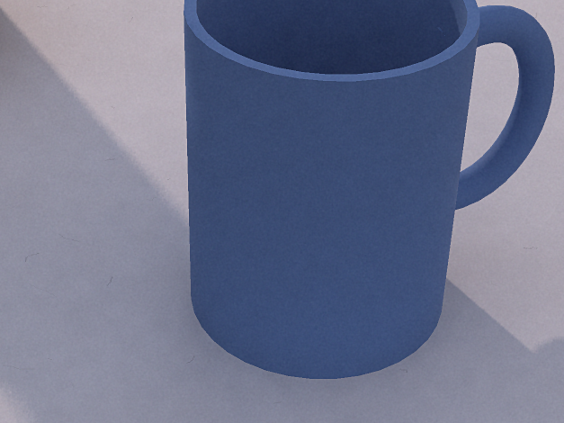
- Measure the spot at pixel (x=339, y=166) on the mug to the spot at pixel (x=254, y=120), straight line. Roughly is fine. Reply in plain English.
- Close to 0.02 m.
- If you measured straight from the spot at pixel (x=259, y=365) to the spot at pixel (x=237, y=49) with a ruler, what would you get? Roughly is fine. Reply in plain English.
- About 0.08 m apart.
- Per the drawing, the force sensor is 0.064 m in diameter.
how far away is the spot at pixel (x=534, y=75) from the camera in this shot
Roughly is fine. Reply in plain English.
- Its depth is about 0.34 m.
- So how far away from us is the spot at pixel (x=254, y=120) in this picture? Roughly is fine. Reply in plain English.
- Close to 0.28 m.
